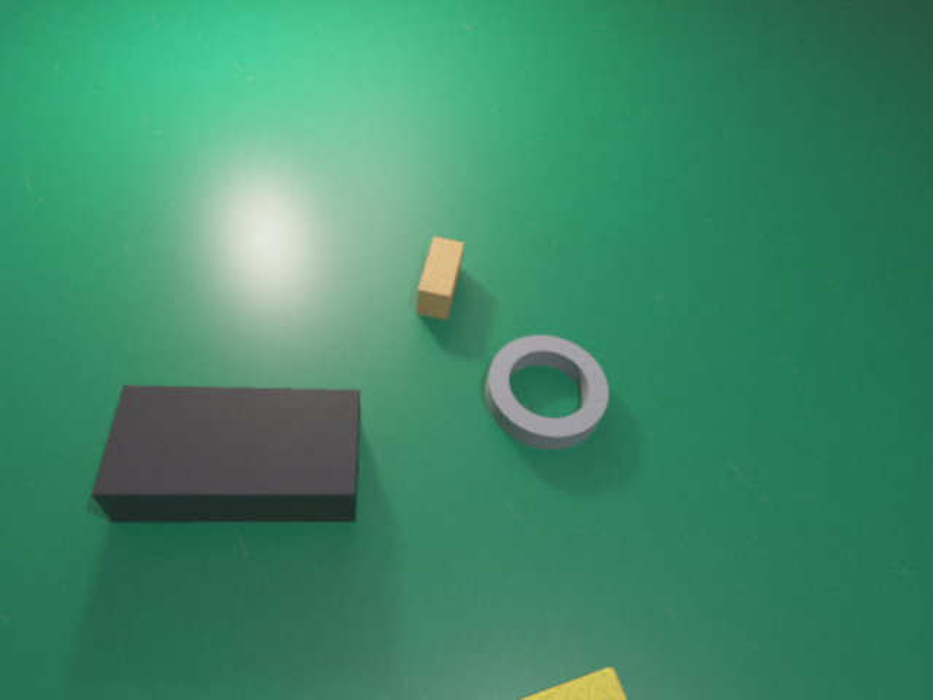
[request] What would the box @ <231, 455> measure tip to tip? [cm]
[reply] 19 cm
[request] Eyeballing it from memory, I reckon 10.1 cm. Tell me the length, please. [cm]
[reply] 19 cm
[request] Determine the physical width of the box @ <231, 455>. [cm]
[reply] 10.7 cm
